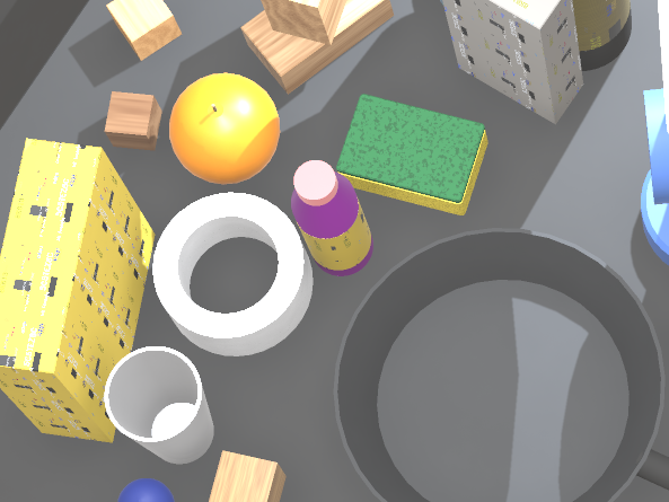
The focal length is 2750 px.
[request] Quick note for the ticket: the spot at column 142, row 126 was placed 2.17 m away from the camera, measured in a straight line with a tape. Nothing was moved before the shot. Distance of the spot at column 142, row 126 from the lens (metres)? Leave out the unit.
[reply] 2.17
